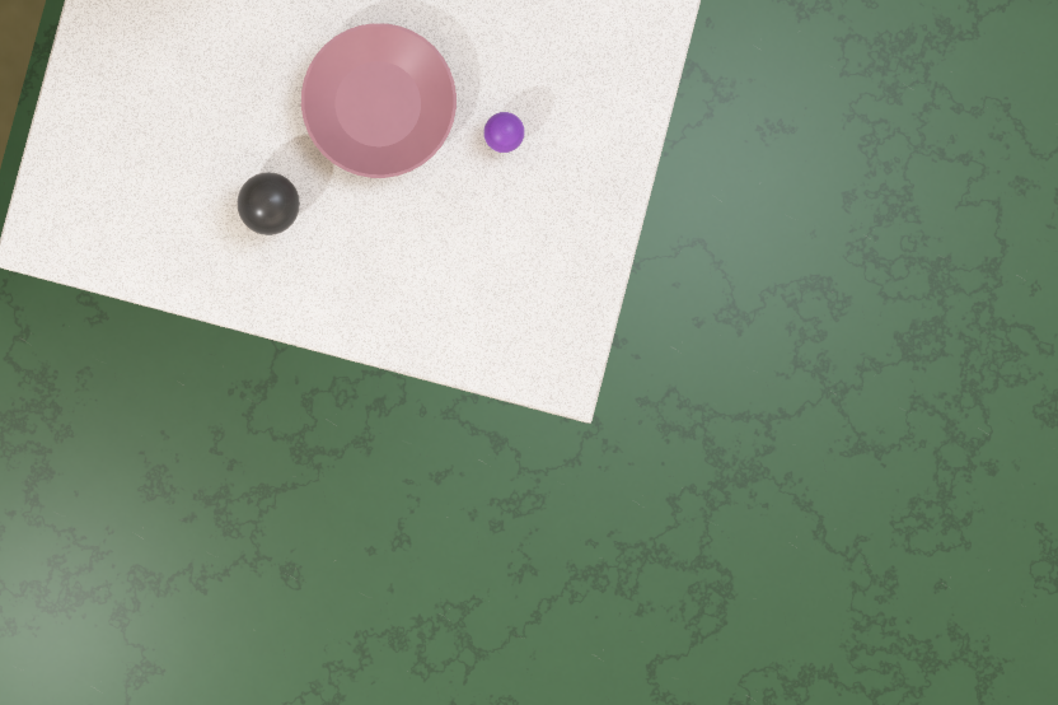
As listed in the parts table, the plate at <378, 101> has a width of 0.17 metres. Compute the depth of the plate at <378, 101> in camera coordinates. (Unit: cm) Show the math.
Physical size ≈ 17.0 cm (from the question)
Endpoints: (302, 100), (455, 100)
Apparent size = 455 − 302 = 153 px
Focal length ≈ 2020 px
Distance from the camera = focal length × physical size ÷ apparent size = 2020 × 17.0 ÷ 153 = 224.4 cm
